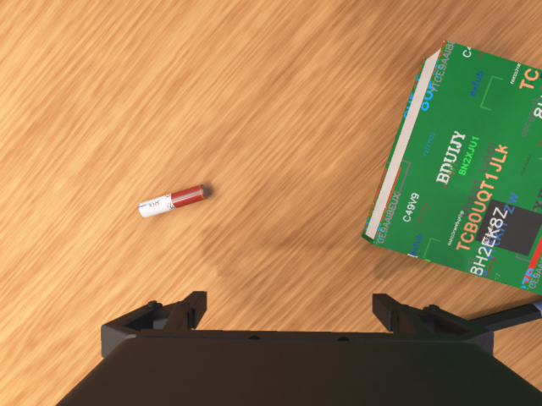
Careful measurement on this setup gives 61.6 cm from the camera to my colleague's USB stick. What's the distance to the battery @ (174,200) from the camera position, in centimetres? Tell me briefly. 16.4 centimeters, roughly.
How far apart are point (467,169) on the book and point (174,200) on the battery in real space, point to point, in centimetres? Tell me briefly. Roughly 17.9 centimeters.
